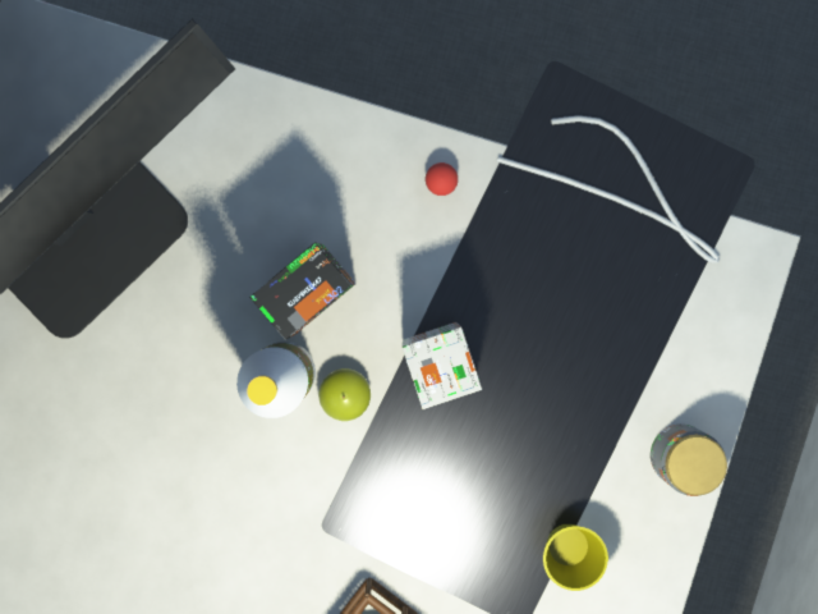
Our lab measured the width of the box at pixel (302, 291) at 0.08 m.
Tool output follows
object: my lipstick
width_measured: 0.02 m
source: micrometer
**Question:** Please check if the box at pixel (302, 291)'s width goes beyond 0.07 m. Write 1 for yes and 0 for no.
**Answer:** 1

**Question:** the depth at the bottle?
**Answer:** 2.12 m

